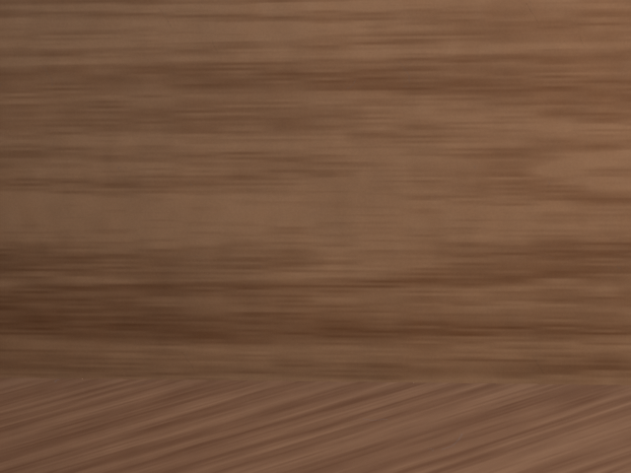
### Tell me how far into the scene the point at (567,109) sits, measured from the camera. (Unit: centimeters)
77.5 cm.

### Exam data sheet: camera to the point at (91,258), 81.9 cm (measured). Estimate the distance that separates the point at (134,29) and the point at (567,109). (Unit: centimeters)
15.5 cm.

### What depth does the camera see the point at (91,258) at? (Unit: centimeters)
81.9 cm.

